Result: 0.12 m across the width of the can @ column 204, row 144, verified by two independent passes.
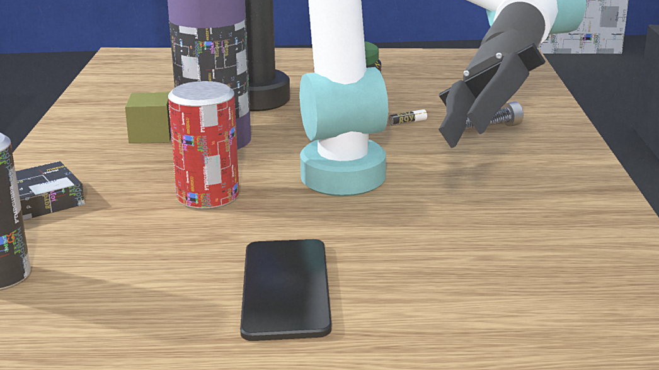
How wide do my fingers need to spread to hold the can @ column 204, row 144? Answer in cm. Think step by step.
True size = 12.0 cm (your figure)
There's nothing to calculate: the width is 12.0 cm.
